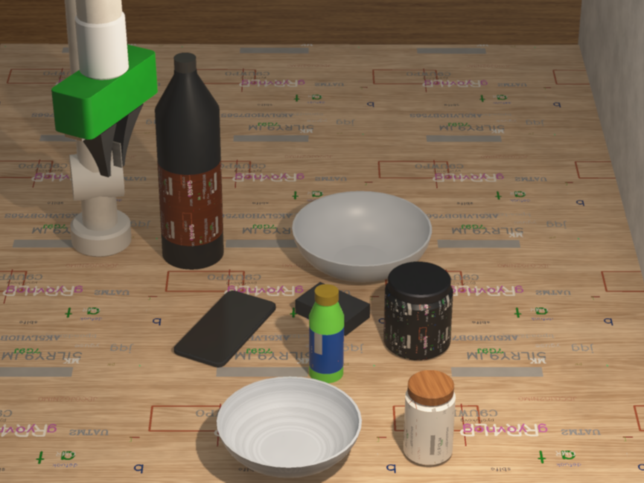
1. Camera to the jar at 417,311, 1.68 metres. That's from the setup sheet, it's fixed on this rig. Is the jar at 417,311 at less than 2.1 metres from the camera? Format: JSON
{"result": true}
